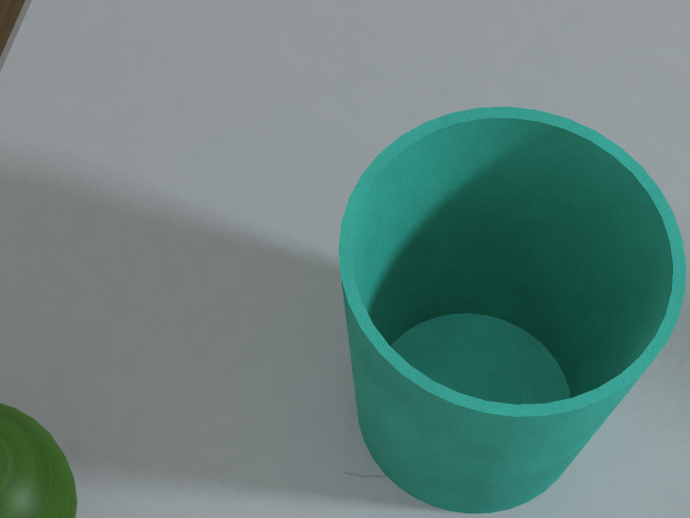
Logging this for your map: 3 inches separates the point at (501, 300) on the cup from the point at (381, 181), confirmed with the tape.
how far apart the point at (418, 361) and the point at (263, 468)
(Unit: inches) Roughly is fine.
2
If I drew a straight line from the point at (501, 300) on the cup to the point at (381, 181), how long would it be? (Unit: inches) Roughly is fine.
3
